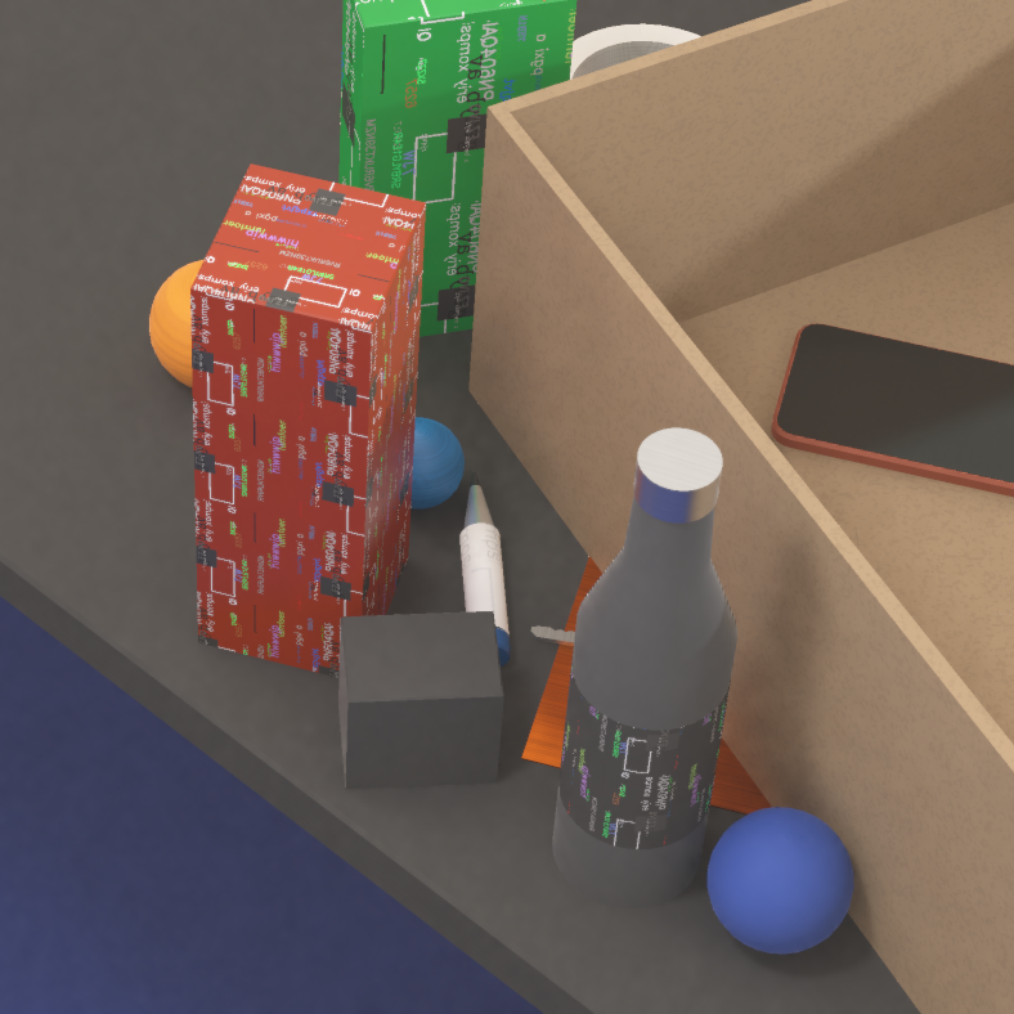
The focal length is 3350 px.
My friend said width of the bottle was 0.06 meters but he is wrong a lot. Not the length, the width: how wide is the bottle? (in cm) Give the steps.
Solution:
Depth ≈ 123.9 cm
Endpoints: (573, 659), (730, 677)
Apparent span = sqrt((730 - 573)^2 + (677 - 659)^2) = 158 px
Real span = depth * apparent span / focal length = 123.9 * 158 / 3350 = 5.8 cm
